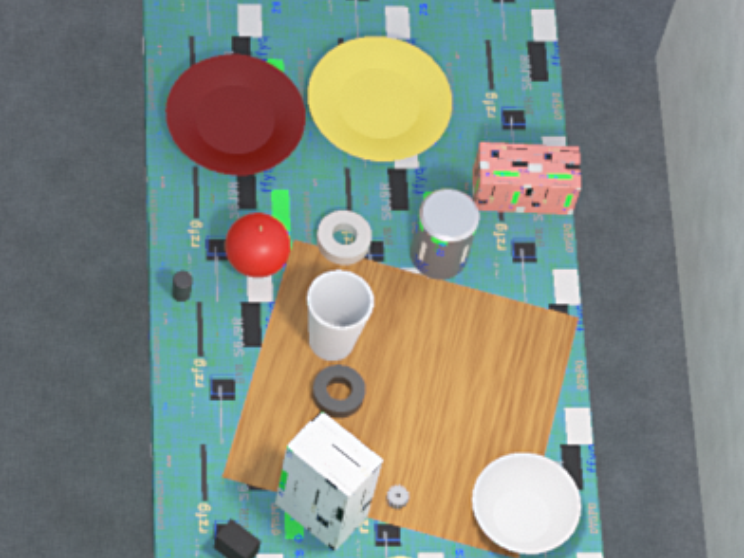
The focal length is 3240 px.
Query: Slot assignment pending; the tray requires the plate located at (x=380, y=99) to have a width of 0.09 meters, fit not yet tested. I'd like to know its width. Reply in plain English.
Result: It's about 0.18 meters across.
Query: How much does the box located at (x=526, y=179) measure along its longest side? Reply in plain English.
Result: It's 0.13 meters long.
